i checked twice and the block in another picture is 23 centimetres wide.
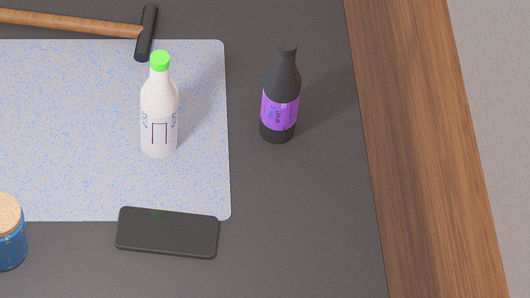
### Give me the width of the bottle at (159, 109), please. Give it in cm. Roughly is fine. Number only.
6

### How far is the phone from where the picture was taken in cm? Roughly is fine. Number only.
222

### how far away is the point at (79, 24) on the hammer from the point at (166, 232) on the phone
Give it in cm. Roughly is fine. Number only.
43

